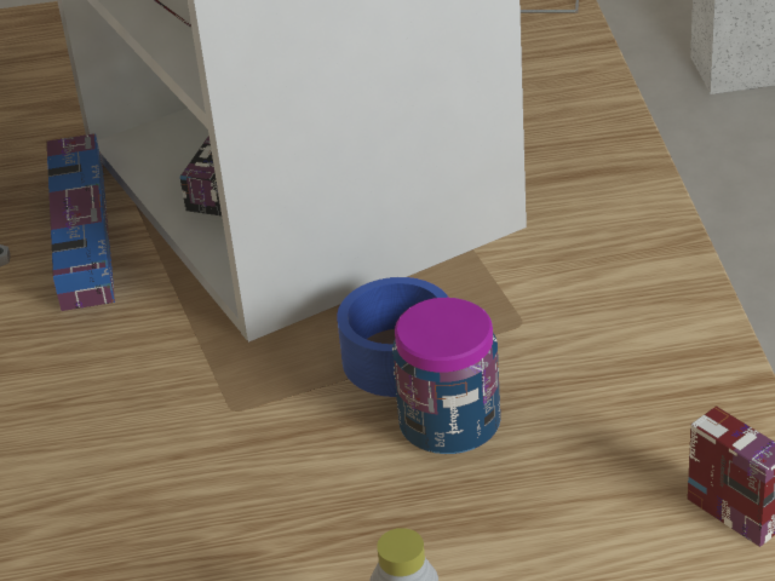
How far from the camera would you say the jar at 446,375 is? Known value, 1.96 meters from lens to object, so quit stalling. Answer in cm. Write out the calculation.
Depth ≈ 196.0 cm (your figure)
Answer: 196.0 cm
